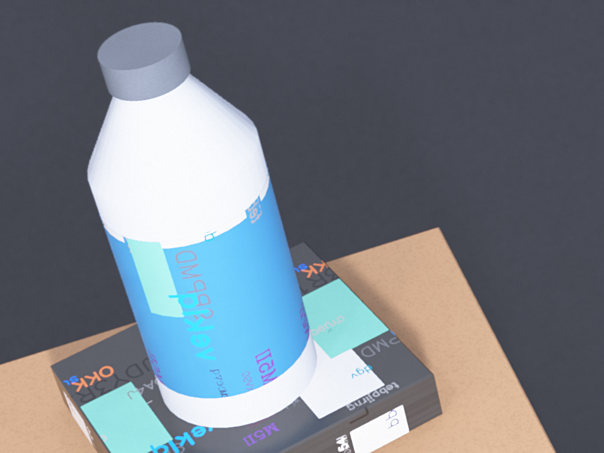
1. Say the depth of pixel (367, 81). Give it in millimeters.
1243 millimetres
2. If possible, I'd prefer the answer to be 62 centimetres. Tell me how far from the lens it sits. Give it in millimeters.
1243 millimetres
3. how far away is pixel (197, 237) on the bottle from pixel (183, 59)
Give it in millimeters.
63 millimetres
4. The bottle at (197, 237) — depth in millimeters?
662 millimetres
